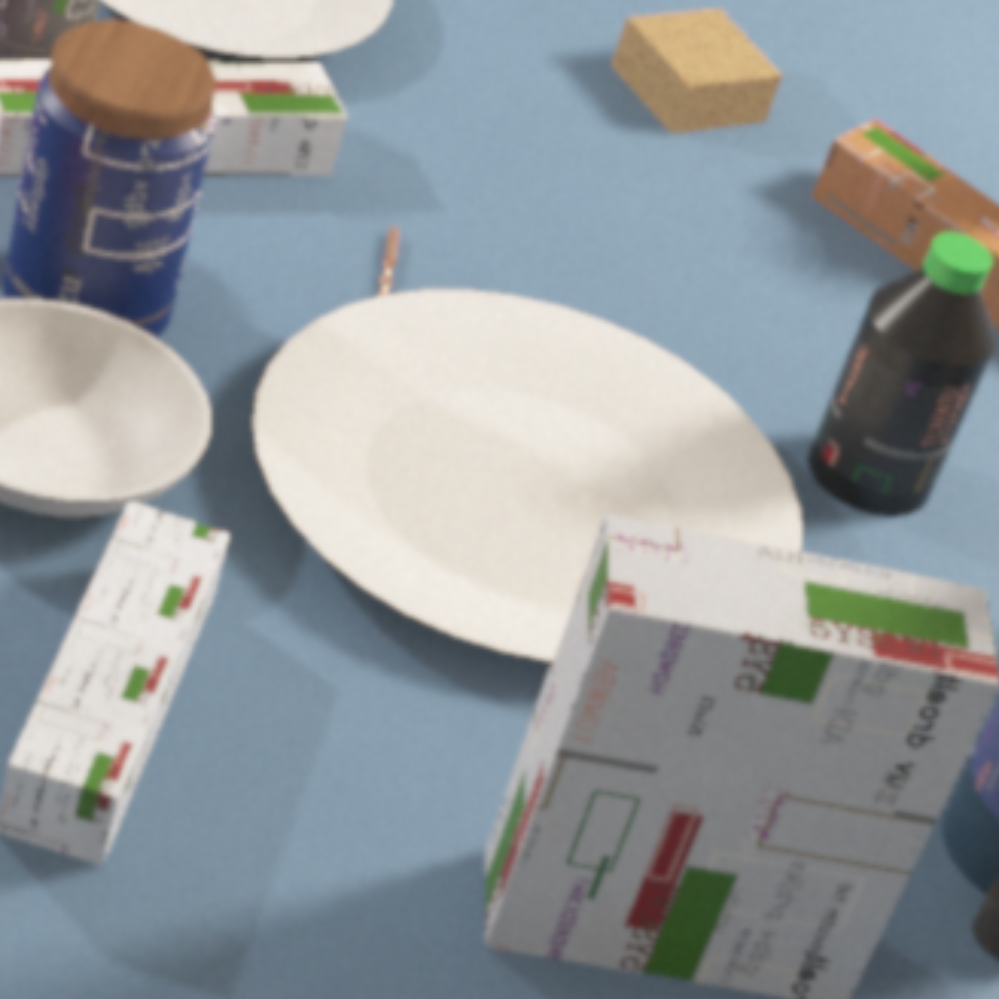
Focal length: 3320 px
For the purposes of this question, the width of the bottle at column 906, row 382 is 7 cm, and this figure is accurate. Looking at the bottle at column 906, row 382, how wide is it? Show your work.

Physical size = 7.0 cm (from the question)
No estimate is needed, so the answer is 7.0 cm.
